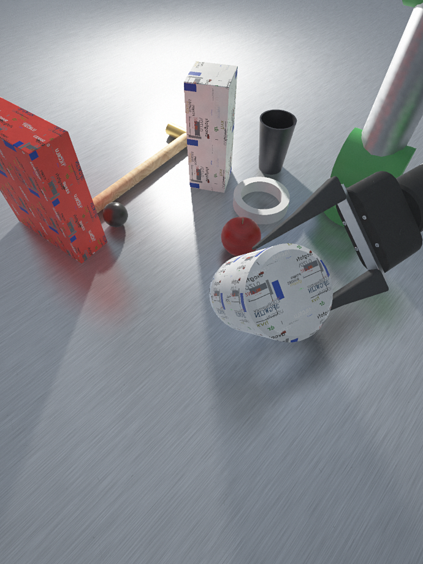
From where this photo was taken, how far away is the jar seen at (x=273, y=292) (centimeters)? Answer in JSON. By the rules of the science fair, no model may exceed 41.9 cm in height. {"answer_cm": 29.4}
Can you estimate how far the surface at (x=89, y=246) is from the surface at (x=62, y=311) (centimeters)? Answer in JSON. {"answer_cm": 11.3}
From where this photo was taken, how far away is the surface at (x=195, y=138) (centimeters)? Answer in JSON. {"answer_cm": 59.4}
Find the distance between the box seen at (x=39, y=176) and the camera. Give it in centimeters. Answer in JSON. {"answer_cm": 43.2}
